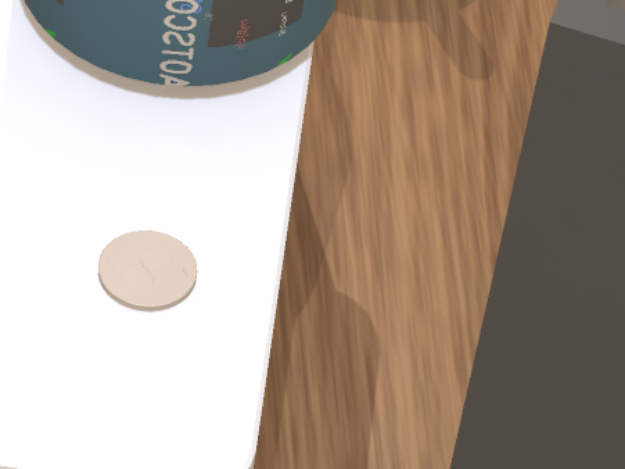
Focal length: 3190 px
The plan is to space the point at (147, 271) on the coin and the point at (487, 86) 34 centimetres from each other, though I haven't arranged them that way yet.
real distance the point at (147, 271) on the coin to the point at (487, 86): 27.7 centimetres.
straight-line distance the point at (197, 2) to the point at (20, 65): 4.9 centimetres.
